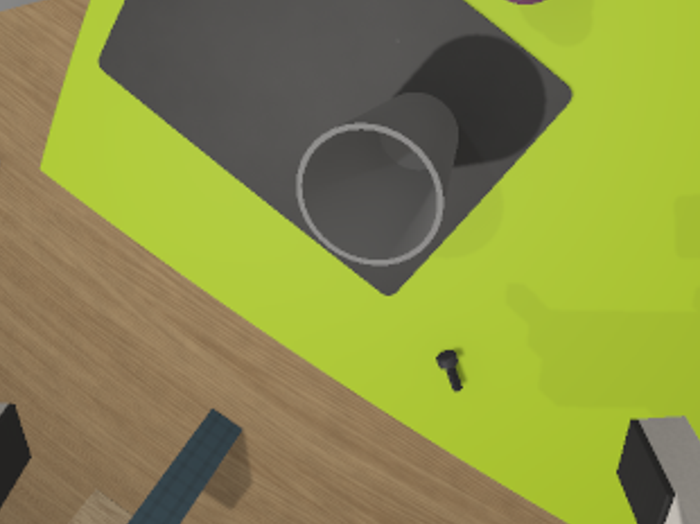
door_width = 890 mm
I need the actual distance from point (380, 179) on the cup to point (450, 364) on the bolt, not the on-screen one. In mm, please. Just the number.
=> 155
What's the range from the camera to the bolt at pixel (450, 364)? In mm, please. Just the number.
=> 489
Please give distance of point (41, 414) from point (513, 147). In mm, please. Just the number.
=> 2085
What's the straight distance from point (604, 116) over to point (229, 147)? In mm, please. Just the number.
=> 256
